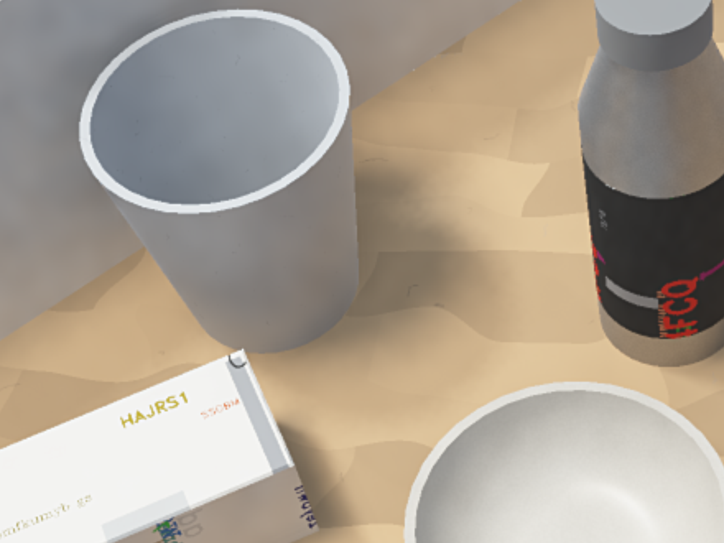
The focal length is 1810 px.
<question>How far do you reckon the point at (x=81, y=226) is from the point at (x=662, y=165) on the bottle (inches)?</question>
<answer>8.1 inches</answer>
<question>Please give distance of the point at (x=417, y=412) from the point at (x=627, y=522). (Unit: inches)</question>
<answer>3.1 inches</answer>
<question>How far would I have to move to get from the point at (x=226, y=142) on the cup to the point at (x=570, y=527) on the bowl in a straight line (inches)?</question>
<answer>6.7 inches</answer>
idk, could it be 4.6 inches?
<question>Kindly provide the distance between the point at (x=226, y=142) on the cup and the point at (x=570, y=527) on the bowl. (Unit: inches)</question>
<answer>6.7 inches</answer>
